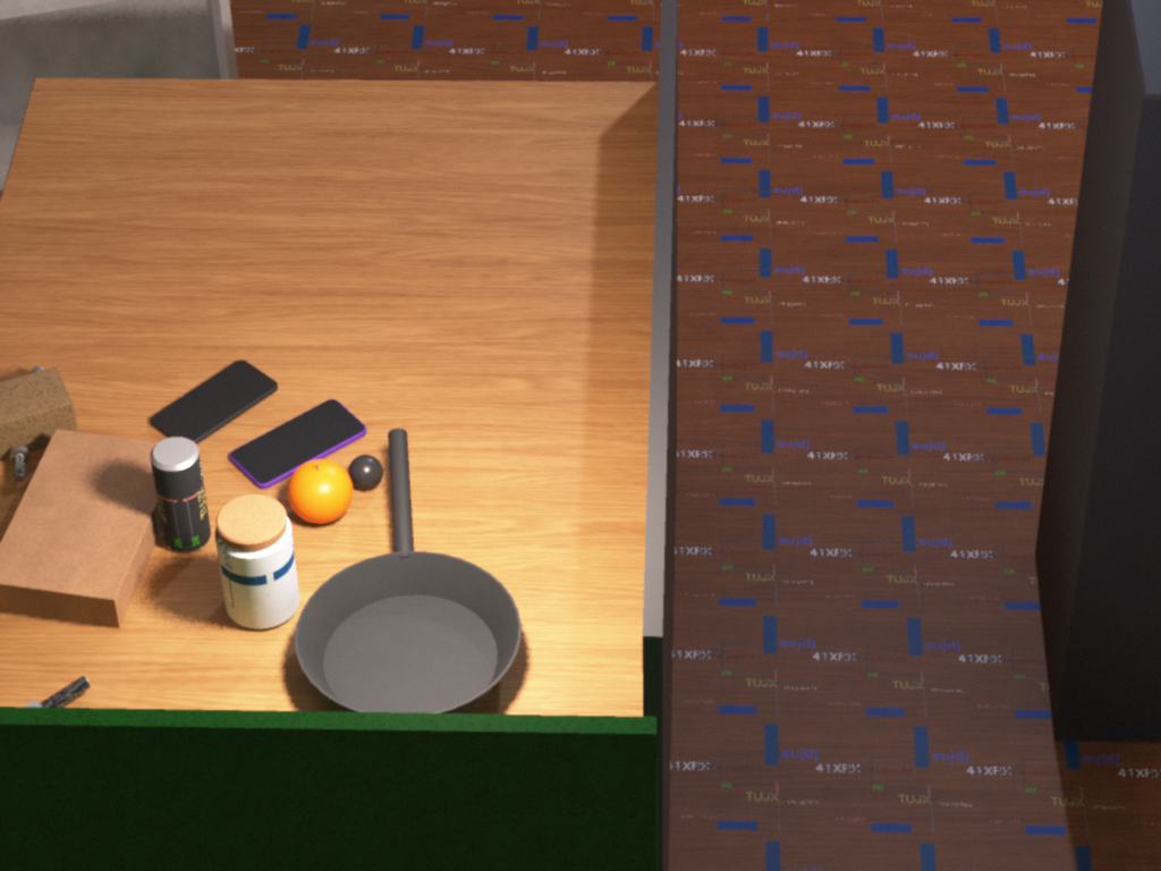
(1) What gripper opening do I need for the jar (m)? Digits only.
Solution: 0.08
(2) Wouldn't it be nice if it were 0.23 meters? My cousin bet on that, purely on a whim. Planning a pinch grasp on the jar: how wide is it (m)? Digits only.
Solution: 0.08
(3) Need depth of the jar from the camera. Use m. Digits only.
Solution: 3.11
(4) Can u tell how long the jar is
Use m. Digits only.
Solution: 0.15
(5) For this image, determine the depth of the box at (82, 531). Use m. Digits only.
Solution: 3.24
